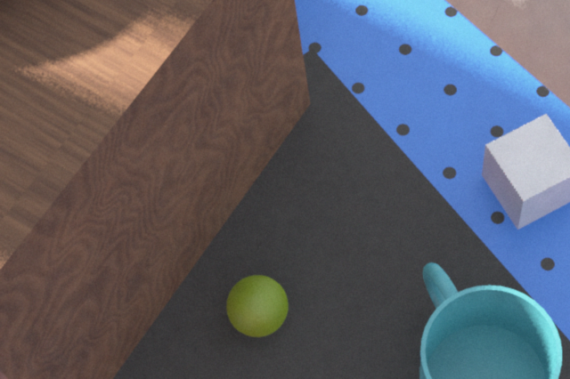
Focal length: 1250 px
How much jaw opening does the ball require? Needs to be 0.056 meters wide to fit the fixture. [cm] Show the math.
Distance from the camera ≈ 85.8 cm
Endpoints: (235, 327), (279, 283)
Size in the image = √((279 - 235)² + (327 - 283)²) = 62 px
Physical size = distance from the camera × size in the image / focal length = 85.8 × 62 / 1250 = 4.3 cm
